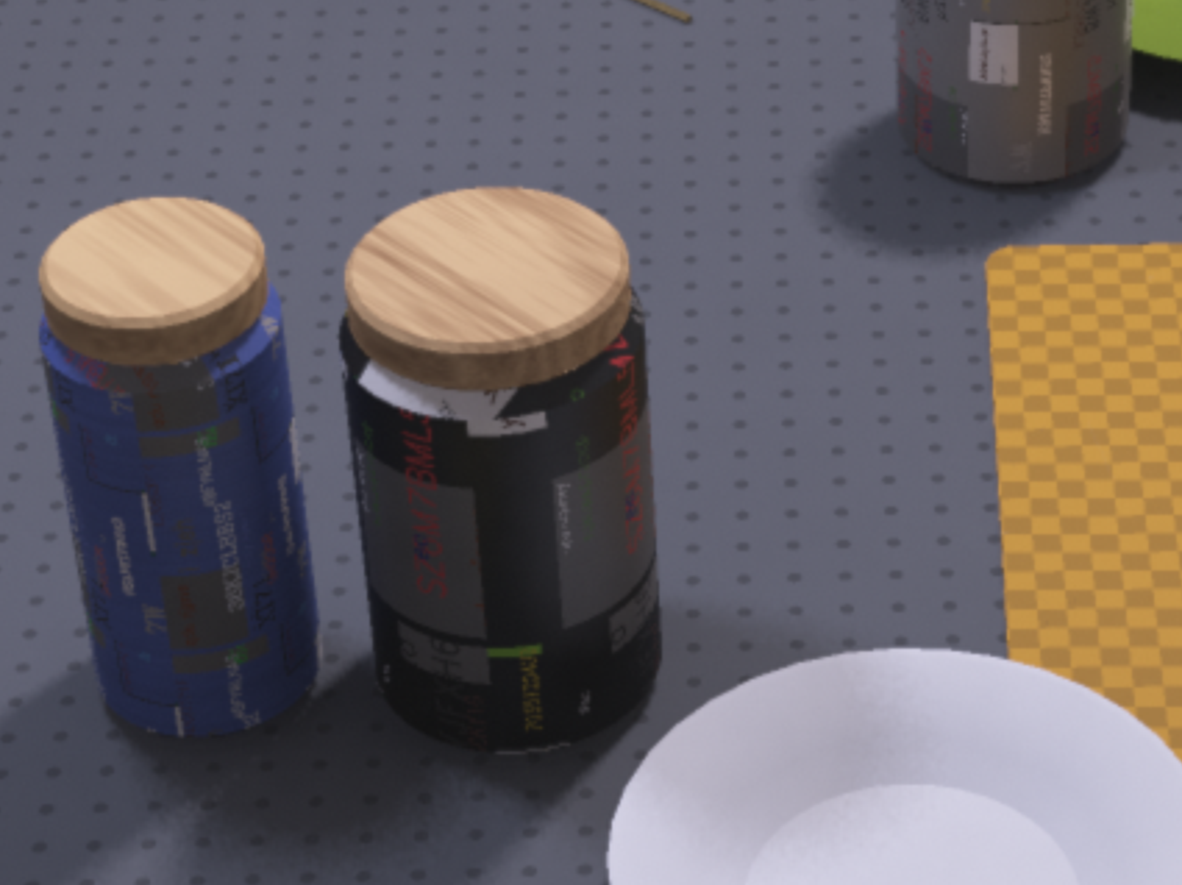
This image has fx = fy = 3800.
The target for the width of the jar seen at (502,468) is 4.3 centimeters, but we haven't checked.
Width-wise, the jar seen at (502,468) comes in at 7.5 centimeters.
